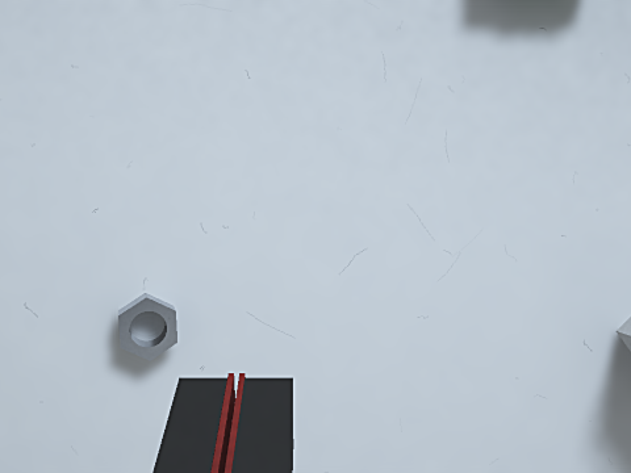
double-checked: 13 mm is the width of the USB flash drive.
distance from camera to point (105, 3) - 213 mm
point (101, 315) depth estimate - 220 mm
